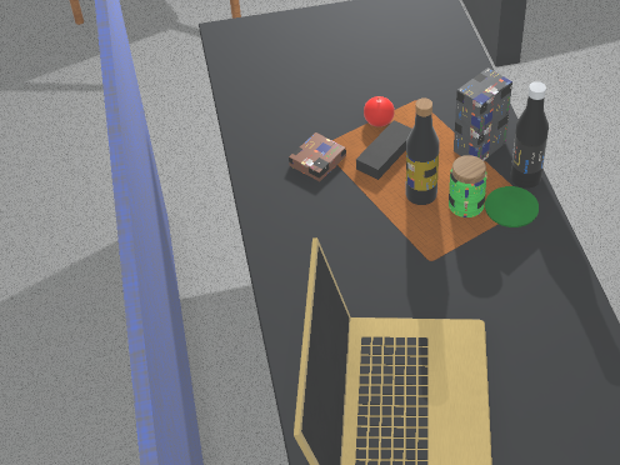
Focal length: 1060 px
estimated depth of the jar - 191 cm
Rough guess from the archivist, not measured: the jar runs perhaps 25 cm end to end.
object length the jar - 12 cm
